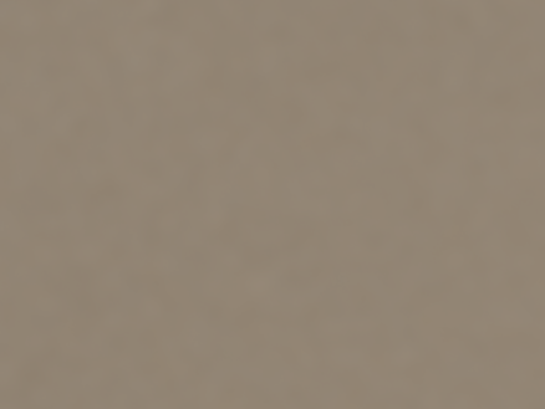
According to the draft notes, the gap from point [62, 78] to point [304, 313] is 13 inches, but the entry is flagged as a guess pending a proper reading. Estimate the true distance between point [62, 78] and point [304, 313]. 3.6 inches
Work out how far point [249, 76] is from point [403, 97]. 1.8 inches
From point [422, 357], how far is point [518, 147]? 2.8 inches
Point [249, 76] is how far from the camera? 40.9 inches
